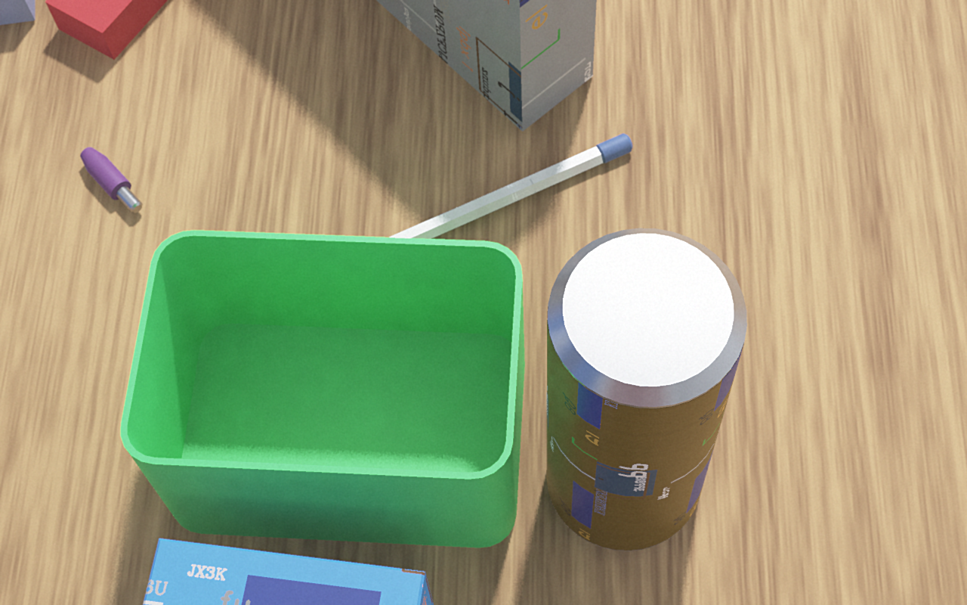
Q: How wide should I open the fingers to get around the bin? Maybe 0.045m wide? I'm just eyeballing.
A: 0.123m
